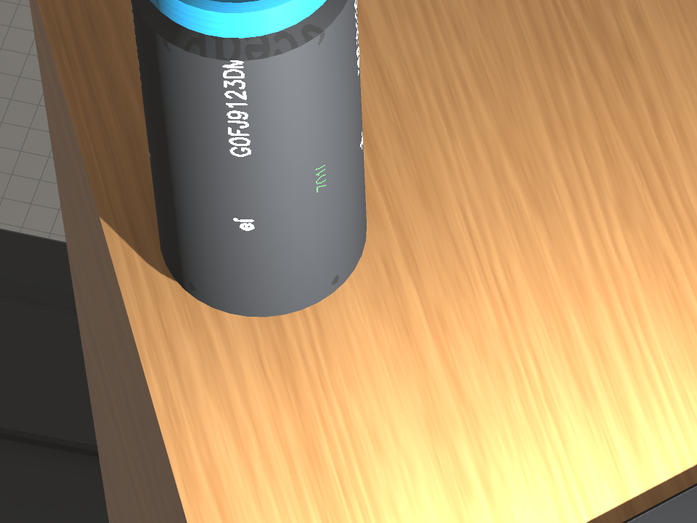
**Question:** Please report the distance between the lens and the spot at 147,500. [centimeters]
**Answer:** 133.7 cm

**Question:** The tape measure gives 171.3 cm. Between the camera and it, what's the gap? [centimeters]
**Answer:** 171.3 cm

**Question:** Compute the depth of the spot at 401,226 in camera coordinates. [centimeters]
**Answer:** 158.3 cm

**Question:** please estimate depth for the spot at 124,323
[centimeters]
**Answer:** 159.2 cm

